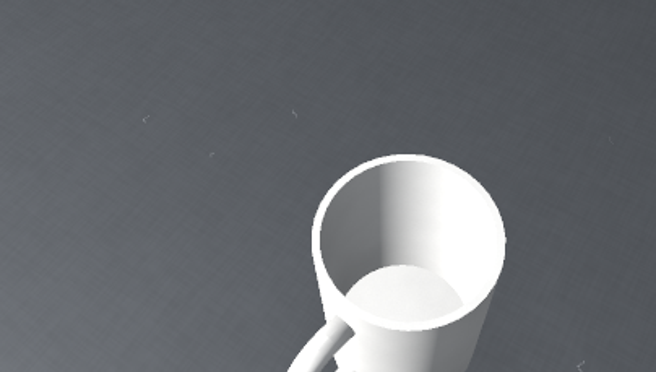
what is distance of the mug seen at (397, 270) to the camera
14 inches
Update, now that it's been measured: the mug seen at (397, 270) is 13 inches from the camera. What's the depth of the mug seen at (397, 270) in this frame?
13 inches
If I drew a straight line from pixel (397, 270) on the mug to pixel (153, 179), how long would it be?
5.3 inches
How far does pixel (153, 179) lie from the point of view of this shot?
14.6 inches
